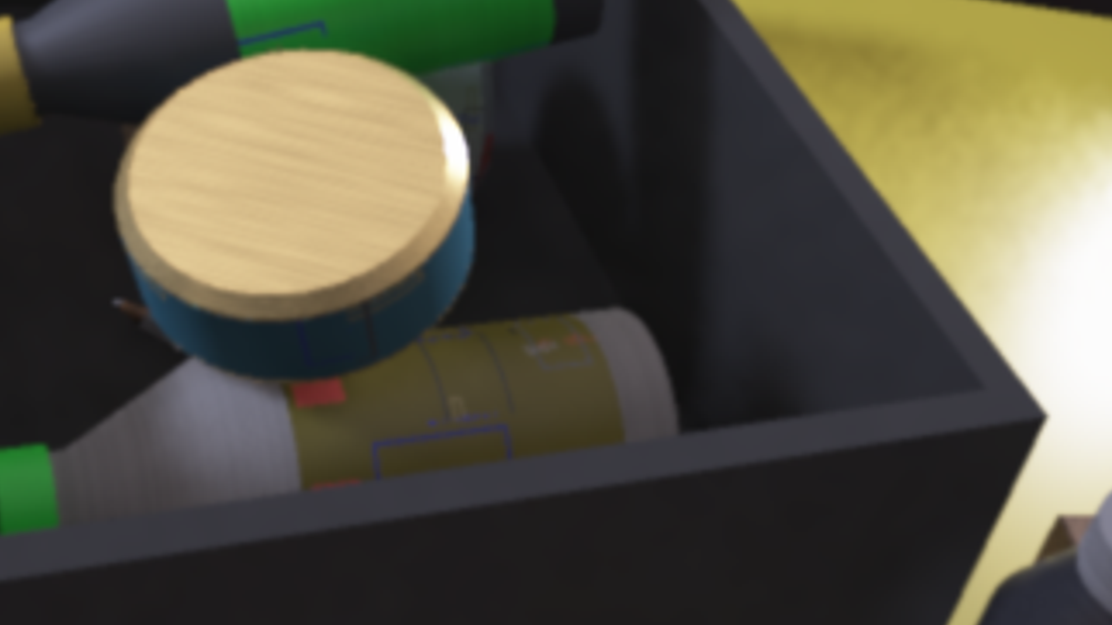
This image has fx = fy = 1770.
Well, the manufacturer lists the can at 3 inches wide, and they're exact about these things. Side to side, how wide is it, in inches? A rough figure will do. 3 inches.
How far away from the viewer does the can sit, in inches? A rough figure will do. 15 inches.
